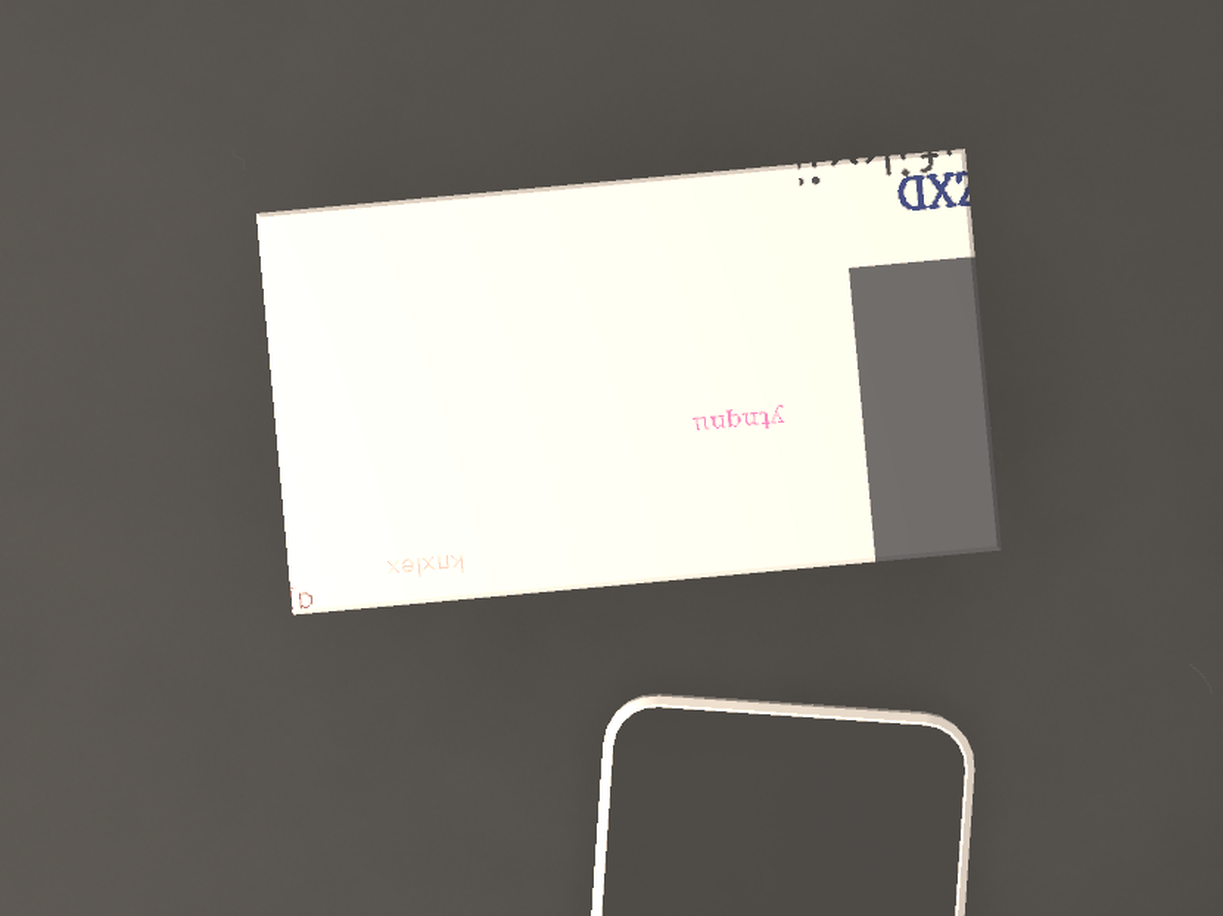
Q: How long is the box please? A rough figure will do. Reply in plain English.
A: It's about 12 cm long.
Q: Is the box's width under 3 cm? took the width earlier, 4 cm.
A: nope
